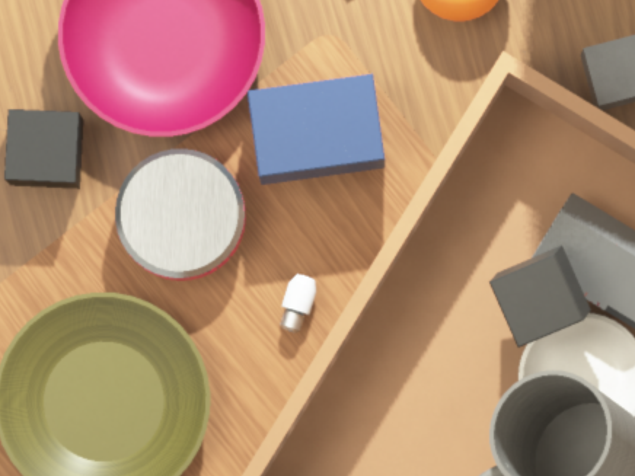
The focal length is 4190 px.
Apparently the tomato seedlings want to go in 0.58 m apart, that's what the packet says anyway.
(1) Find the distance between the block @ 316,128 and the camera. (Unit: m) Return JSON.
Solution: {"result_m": 2.72}
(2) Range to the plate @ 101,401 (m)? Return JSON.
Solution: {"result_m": 2.77}
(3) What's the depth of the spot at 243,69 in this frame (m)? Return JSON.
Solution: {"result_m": 2.77}
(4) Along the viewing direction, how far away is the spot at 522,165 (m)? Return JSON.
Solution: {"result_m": 2.78}
